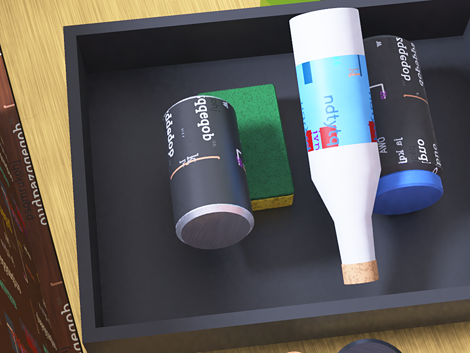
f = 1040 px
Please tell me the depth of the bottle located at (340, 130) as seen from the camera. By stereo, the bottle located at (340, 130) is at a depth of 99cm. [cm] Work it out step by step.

Distance from the camera: about 99.0 cm (your figure)
No estimate is needed, so the answer is 99.0 cm.
